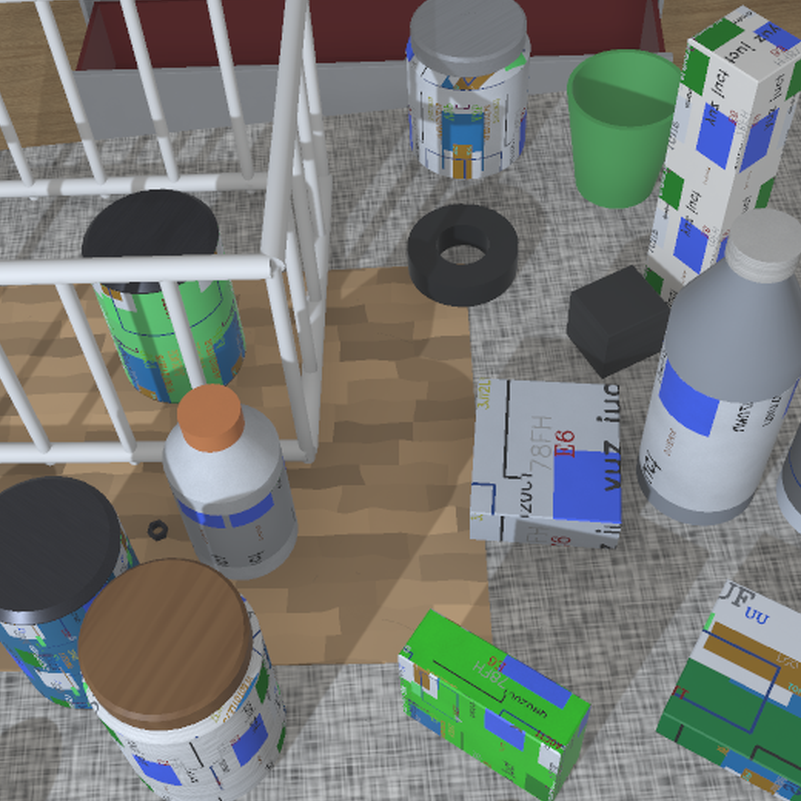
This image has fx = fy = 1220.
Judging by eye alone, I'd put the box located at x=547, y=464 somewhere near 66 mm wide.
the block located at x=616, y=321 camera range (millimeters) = 670
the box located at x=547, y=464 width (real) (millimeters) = 75
